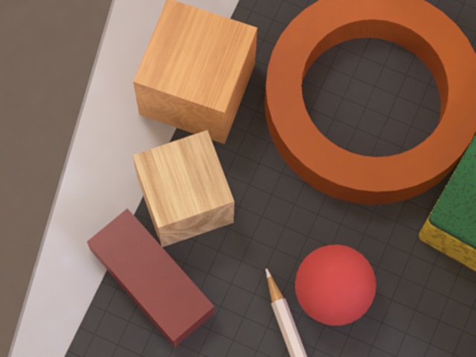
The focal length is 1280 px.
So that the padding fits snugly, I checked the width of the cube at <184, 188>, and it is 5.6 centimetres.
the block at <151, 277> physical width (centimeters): 3.9
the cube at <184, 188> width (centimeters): 5.6
